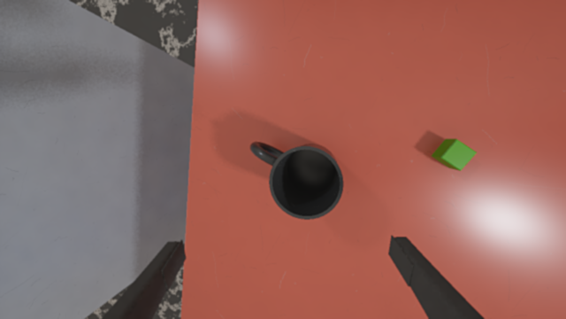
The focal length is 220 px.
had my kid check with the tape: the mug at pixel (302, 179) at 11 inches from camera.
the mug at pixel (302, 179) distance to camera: 11 inches
